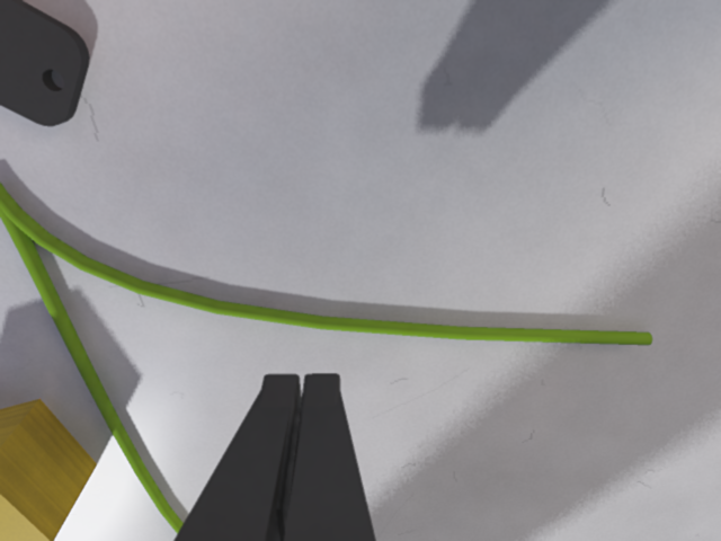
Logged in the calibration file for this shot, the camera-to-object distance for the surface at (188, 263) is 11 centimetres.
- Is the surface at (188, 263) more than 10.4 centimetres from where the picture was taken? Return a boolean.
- true
